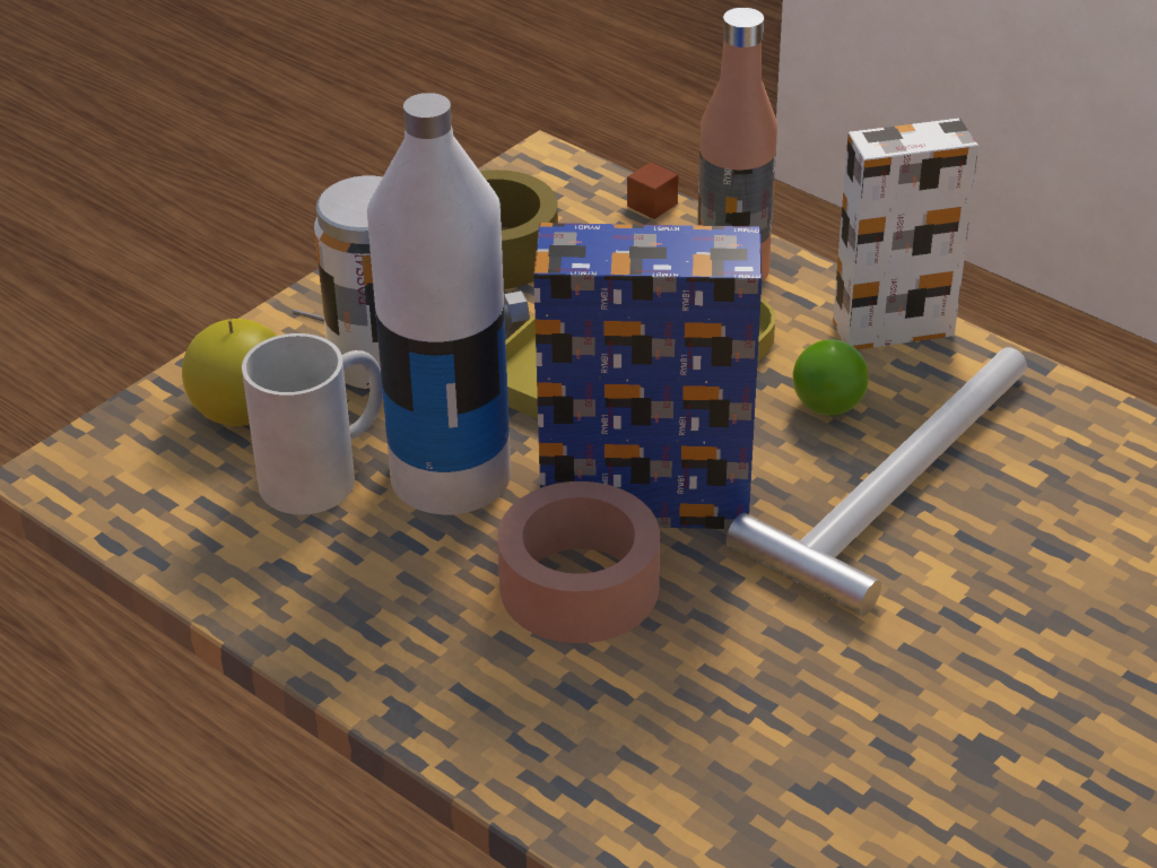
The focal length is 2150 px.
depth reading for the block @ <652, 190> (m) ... 1.8
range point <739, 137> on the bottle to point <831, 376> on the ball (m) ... 0.21
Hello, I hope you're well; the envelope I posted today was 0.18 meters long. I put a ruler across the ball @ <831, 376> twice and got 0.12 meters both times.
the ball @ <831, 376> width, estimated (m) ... 0.12
